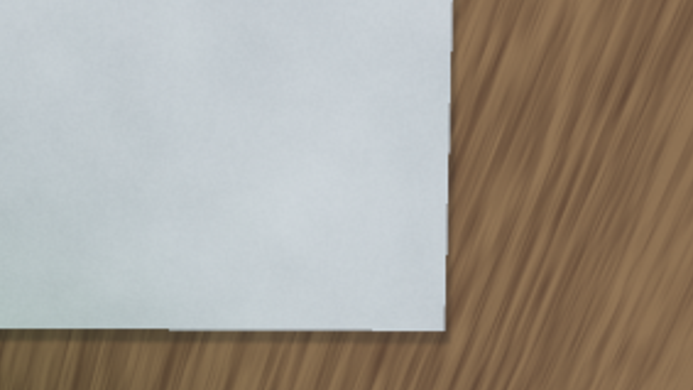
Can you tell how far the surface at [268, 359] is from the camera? 28.5 centimetres
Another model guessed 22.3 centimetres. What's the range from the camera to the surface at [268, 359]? 28.5 centimetres
